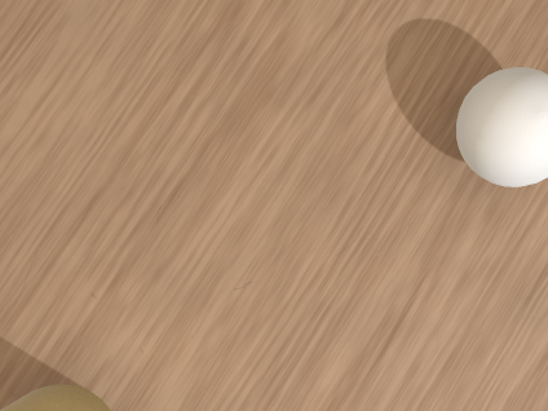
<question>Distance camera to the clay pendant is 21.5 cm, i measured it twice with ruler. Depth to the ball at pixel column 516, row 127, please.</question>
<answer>31.8 cm.</answer>
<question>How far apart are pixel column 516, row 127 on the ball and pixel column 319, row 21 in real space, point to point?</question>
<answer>14.7 cm.</answer>
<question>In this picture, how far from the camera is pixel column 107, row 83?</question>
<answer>39 cm.</answer>
